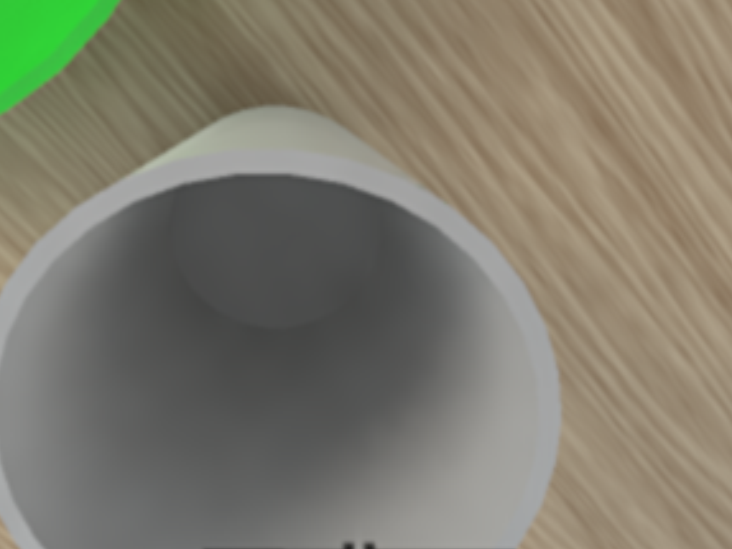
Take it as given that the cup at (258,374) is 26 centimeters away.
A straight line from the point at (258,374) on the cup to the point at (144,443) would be 6 centimeters long.
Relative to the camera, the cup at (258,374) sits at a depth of 26 centimeters.
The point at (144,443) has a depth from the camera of 21 centimeters.
